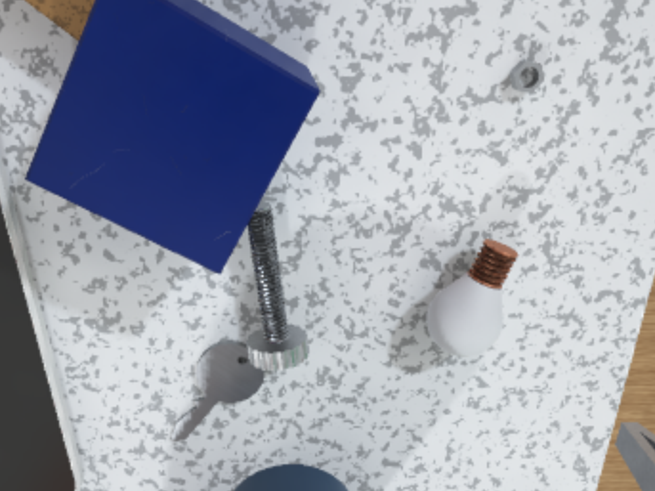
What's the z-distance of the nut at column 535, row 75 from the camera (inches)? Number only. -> 9.7
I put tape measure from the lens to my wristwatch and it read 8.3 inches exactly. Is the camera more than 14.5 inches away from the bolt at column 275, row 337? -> nope
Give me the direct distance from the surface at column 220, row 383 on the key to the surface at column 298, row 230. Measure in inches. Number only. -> 2.8
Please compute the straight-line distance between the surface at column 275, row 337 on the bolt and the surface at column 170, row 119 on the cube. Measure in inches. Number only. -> 4
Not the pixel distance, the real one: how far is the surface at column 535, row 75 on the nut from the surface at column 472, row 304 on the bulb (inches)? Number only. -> 3.2
